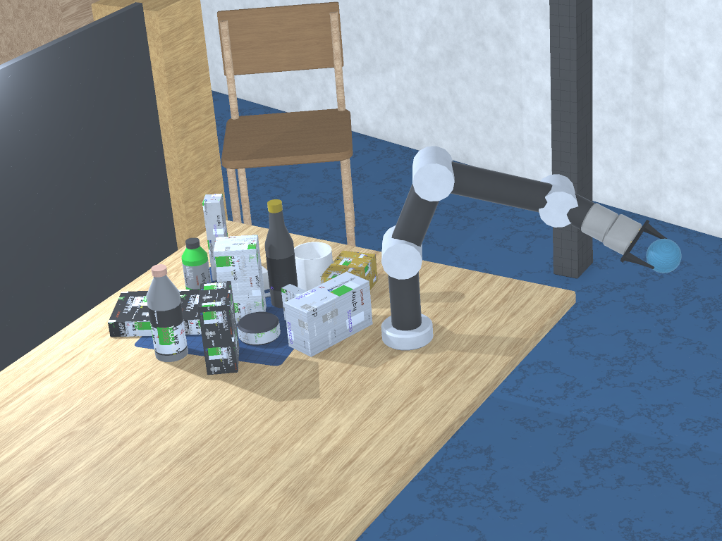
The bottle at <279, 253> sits 3.1 m from the camera.
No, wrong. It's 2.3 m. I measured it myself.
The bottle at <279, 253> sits 2.3 m from the camera.
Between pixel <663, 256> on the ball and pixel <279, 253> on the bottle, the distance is 0.6 m.
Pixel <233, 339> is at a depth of 2.2 m.
